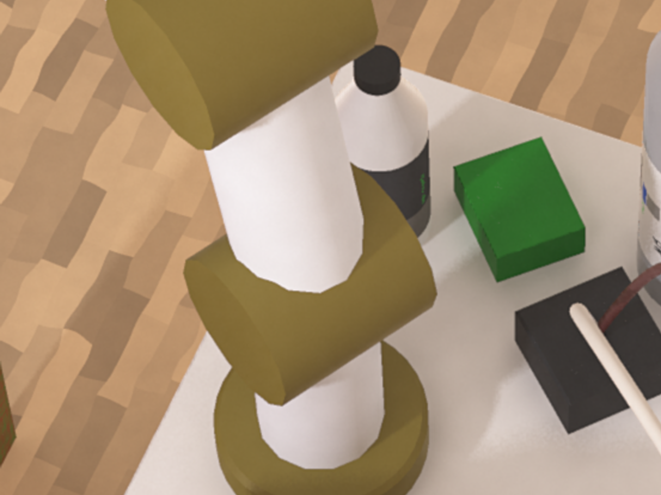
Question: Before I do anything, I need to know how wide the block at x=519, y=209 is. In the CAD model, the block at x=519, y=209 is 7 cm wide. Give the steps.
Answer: Actual size = 7.0 cm (given)
There's nothing to calculate: the width is 7.0 cm.
